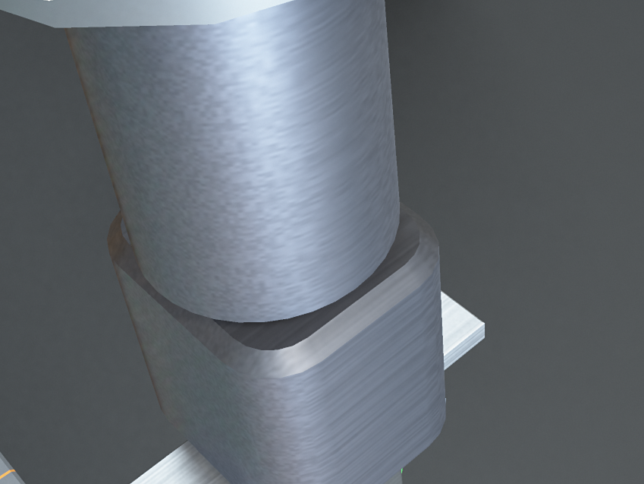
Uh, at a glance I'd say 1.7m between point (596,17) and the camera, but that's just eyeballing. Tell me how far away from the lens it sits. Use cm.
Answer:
approx. 216.3cm
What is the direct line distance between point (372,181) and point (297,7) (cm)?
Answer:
approx. 4.1cm
